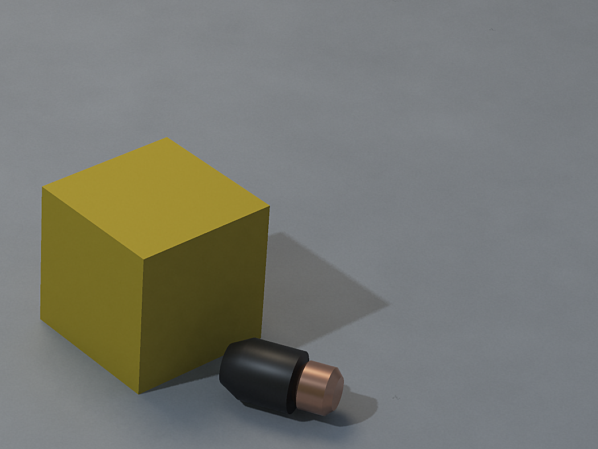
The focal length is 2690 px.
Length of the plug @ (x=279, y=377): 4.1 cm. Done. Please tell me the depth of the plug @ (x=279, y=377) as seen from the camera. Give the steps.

Actual size ~ 4.1 cm (your figure)
Edge pixels: (222, 362), (341, 394)
Size in pixels = sqrt((341 - 222)**2 + (394 - 362)**2) = 123 px
Distance from the camera = focal length * actual size / size in pixels = 2690 * 4.1 / 123 = 89.7 cm
